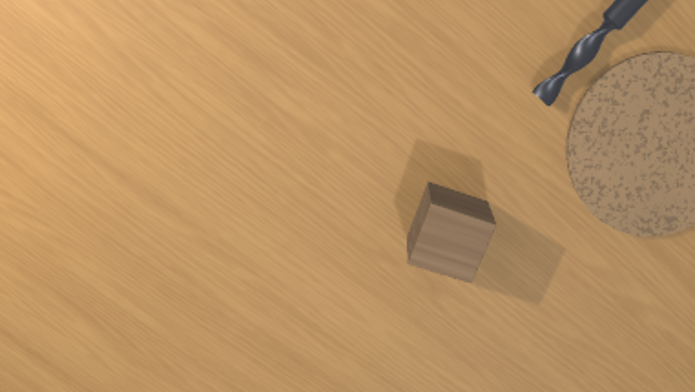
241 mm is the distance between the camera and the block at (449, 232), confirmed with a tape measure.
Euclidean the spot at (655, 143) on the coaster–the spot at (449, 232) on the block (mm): 89
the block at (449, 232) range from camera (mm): 241
